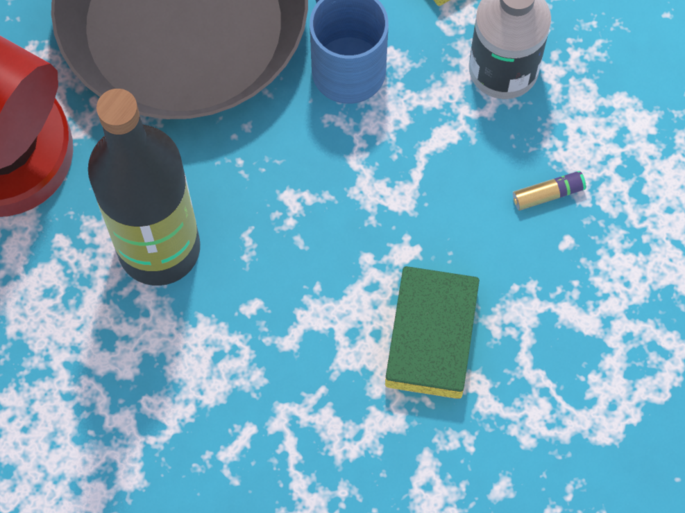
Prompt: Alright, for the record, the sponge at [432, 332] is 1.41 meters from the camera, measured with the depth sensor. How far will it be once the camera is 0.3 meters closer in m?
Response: It works out to 1.11 meters.

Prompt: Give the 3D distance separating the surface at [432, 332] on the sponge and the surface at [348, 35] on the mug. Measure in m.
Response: As the crow flies, the surface at [432, 332] on the sponge to the surface at [348, 35] on the mug is 0.3 meters.

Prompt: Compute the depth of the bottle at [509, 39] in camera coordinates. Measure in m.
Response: Relative to the camera, the bottle at [509, 39] sits at a depth of 1.42 meters.

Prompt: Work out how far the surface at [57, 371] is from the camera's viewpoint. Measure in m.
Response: The camera is separated from the surface at [57, 371] by 1.43 meters.

